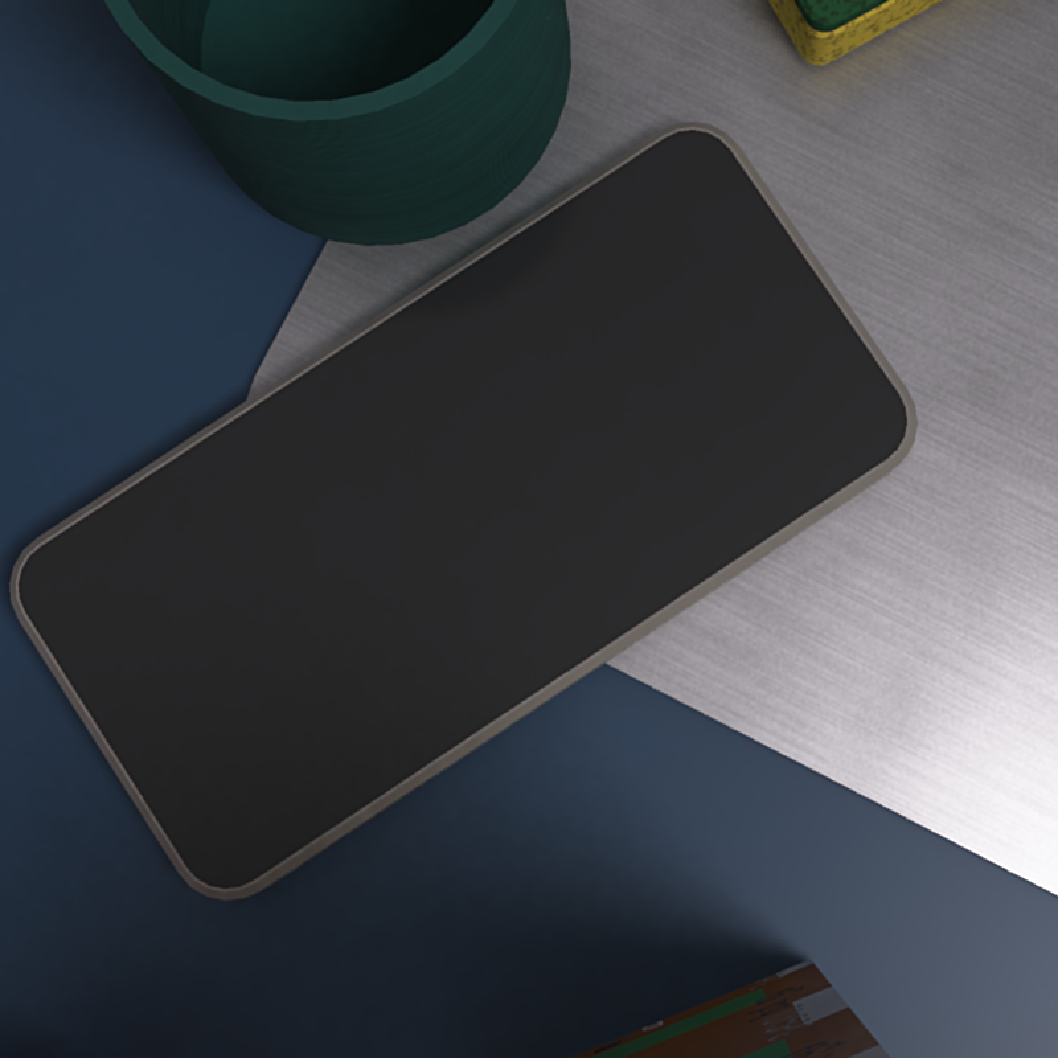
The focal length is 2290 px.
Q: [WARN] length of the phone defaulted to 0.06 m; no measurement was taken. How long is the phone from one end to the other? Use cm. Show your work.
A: Depth ≈ 40.5 cm
Edges: (99, 747), (823, 269)
Apparent size = √((823 − 99)² + (747 − 269)²) = 868 px
True size = depth × apparent size ÷ focal length = 40.5 × 868 ÷ 2290 = 15.4 cm
